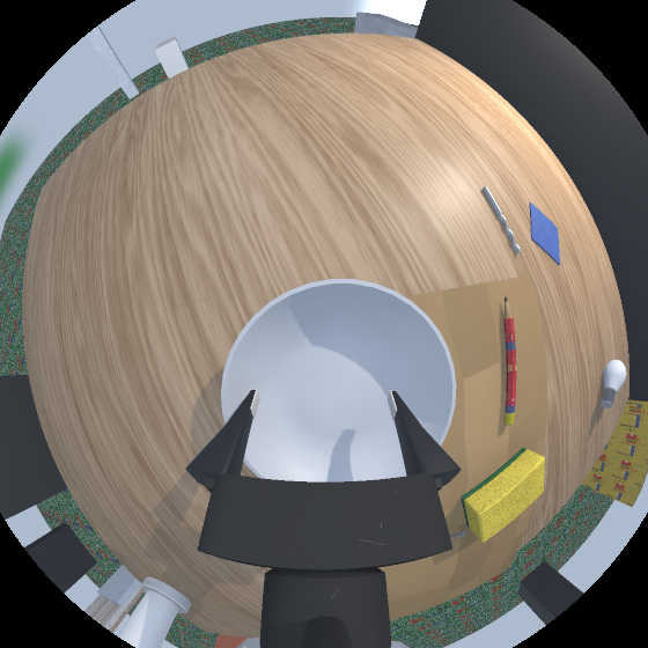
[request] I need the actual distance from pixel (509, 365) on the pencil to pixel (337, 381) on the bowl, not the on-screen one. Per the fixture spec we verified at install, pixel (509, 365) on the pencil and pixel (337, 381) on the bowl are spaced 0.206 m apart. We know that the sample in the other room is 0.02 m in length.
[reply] I get 0.206 m.
